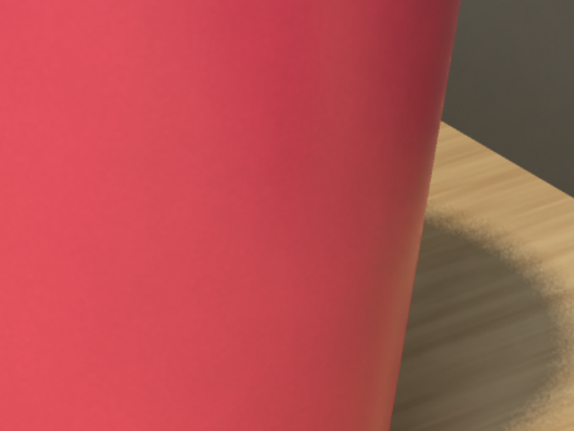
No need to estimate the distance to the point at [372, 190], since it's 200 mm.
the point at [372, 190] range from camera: 200 mm.
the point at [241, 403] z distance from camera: 203 mm.
